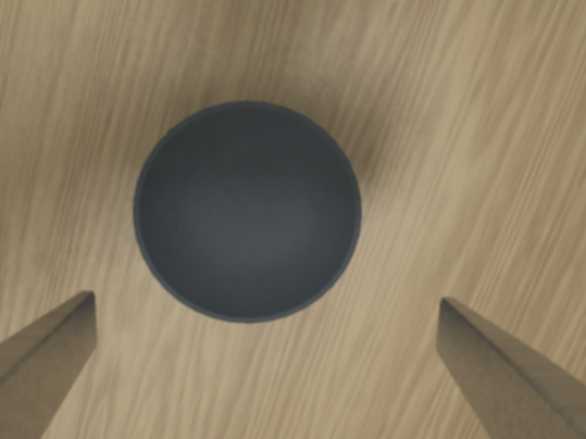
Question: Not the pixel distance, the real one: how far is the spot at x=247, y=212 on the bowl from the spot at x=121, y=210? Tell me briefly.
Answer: The spot at x=247, y=212 on the bowl and the spot at x=121, y=210 are 6.6 centimeters apart.

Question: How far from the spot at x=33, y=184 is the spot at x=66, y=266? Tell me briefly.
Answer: Taking depth into account, the spot at x=66, y=266 and the spot at x=33, y=184 are 4.7 centimeters apart.

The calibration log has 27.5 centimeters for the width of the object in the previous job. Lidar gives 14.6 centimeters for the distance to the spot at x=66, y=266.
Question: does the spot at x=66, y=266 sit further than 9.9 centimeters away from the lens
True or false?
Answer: true

